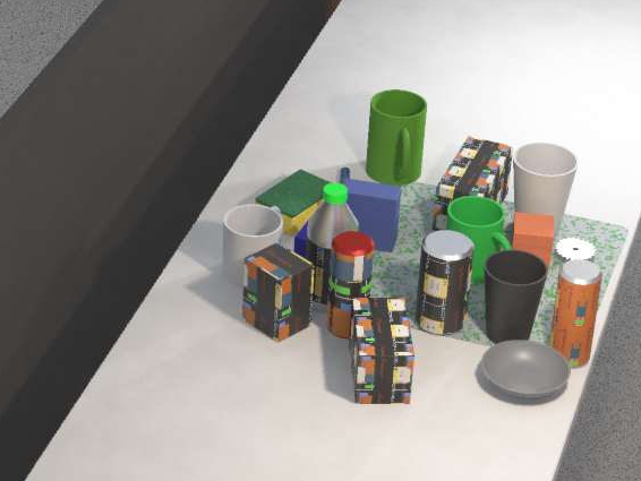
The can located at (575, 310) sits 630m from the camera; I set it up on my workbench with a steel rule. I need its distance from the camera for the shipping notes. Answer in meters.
Roughly 2.66m. The 630m figure must have the wrong number or unit.
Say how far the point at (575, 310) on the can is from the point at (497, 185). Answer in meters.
roughly 0.35m
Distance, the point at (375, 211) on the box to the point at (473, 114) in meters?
Roughly 0.41m in a straight line.
